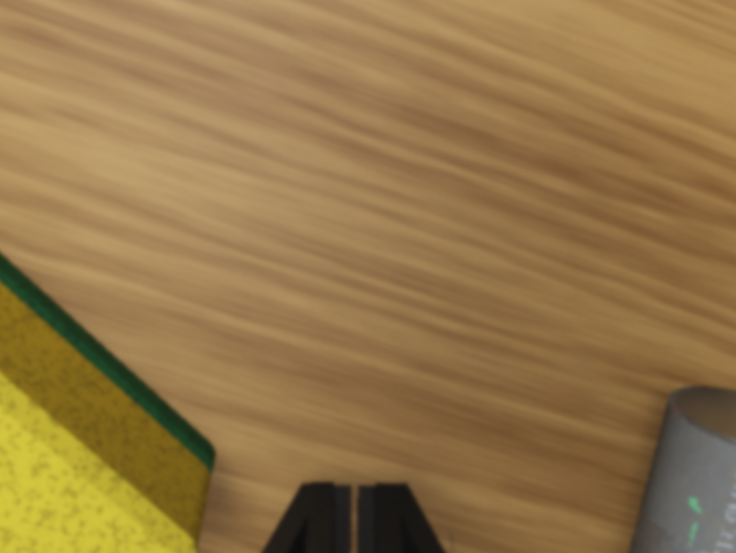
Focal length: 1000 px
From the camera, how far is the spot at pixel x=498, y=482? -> ~151 mm
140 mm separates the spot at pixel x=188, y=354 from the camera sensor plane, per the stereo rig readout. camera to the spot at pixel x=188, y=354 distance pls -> 140 mm
